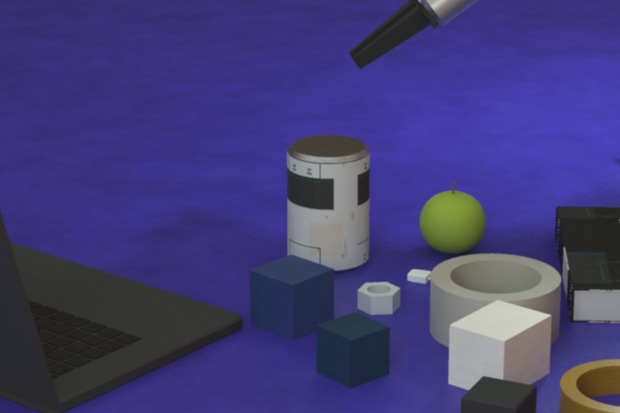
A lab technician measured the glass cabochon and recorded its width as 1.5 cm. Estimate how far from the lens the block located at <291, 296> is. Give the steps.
Actual size ≈ 6.9 cm
Endpoints: (250, 297), (333, 297)
Apparent size = 333 − 250 = 83 px
Focal length ≈ 2080 px
Depth = focal length × actual size / apparent size = 2080 × 6.9 / 83 = 172.9 cm
